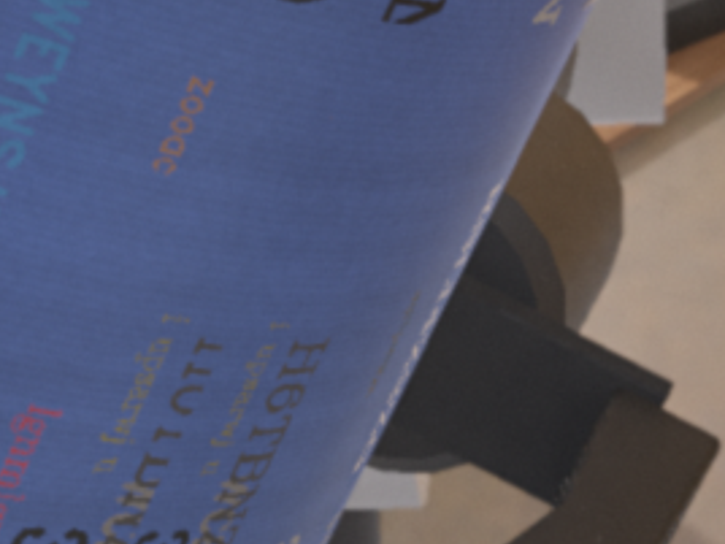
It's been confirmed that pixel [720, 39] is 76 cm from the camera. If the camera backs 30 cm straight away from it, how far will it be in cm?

Going by the figure you gave, it's 106 cm.

